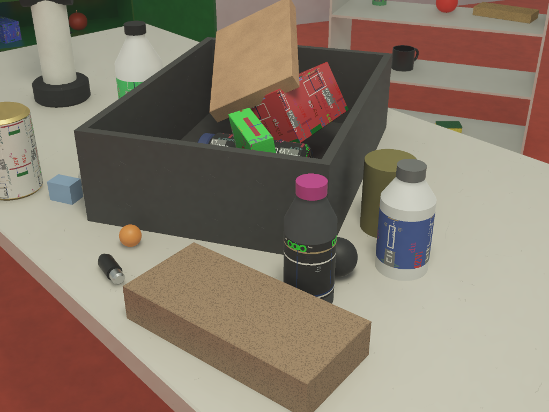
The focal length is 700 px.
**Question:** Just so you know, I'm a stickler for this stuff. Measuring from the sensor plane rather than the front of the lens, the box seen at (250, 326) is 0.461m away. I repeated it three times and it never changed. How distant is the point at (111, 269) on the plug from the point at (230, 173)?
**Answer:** About 0.122m.

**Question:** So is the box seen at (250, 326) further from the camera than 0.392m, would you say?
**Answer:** Yep.

